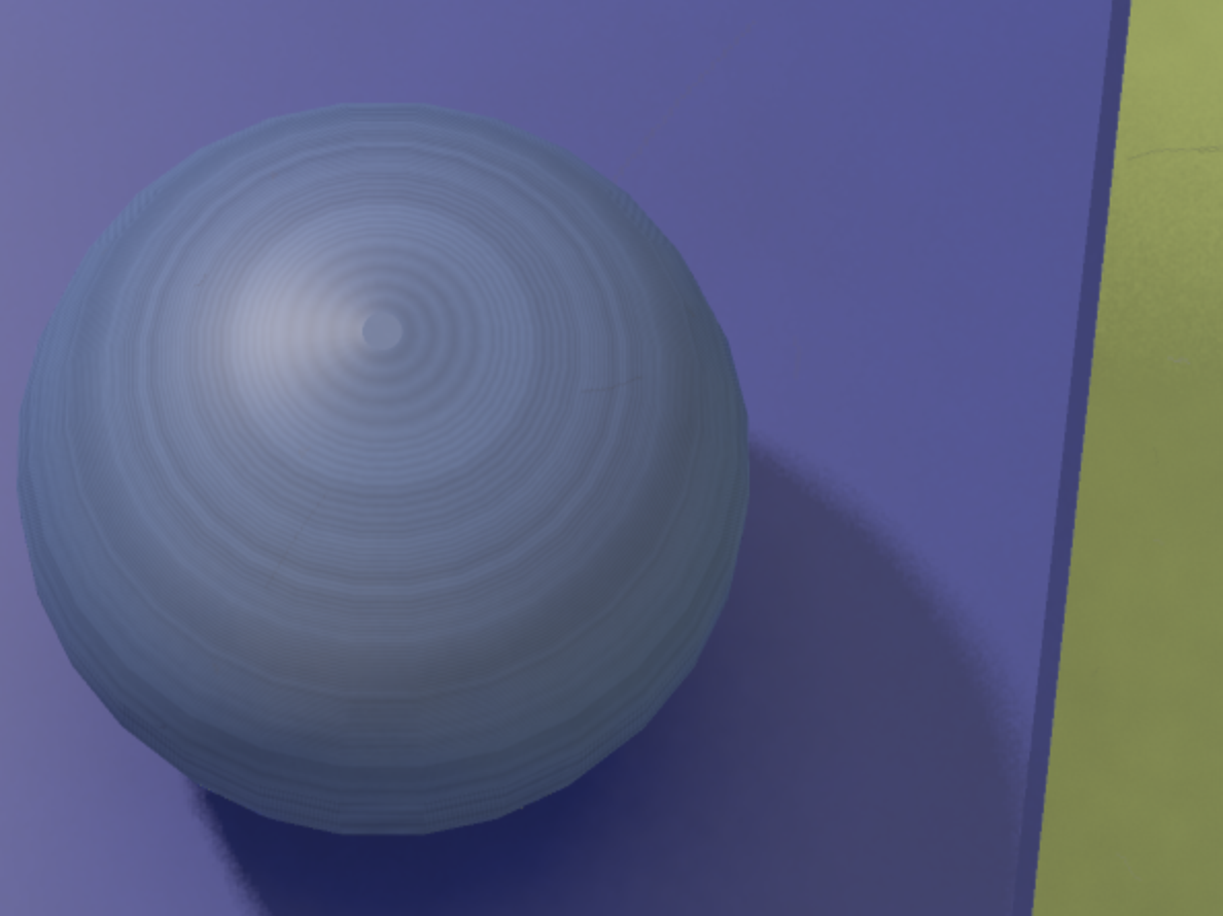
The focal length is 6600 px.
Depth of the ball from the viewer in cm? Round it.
57 centimetres
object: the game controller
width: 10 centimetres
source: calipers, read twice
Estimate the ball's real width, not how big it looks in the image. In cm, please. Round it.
7 centimetres
